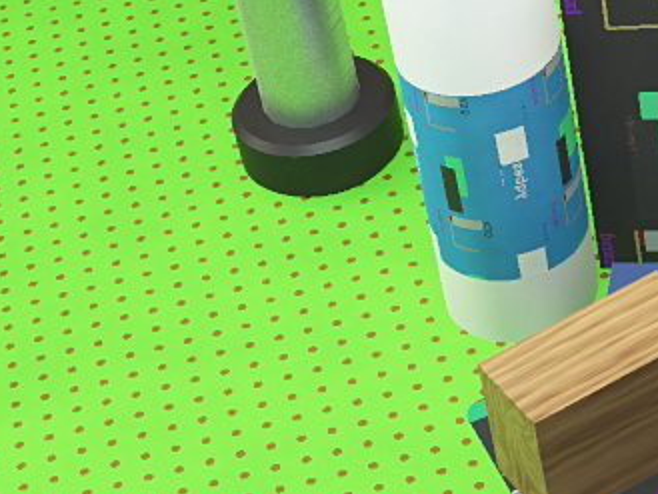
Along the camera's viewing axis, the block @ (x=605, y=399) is 106 centimetres out.
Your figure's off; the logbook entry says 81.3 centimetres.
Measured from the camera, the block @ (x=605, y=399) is 81.3 centimetres away.
